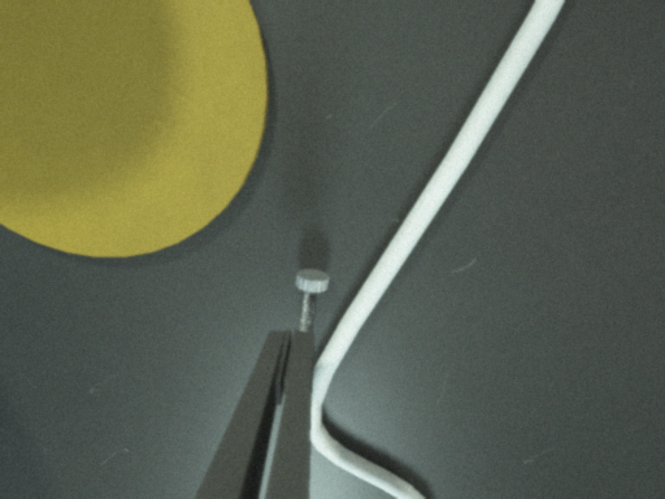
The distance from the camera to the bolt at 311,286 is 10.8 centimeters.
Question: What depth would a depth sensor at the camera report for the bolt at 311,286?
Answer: The answer is 10.8 centimeters.

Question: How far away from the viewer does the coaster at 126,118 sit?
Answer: The camera is 10 centimeters from the coaster at 126,118.

